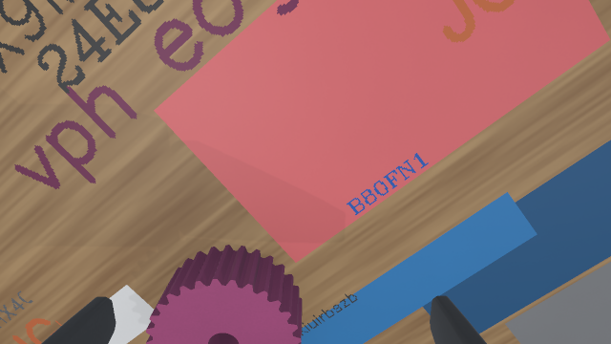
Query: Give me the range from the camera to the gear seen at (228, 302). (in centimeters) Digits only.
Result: 14.6
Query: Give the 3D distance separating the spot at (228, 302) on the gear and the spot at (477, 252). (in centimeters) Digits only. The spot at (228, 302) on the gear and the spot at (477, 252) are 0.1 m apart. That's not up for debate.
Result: 10
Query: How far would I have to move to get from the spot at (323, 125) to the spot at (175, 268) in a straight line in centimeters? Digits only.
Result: 8.5
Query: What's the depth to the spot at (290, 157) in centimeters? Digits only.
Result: 15.5
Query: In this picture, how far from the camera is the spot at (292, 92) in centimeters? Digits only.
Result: 14.8
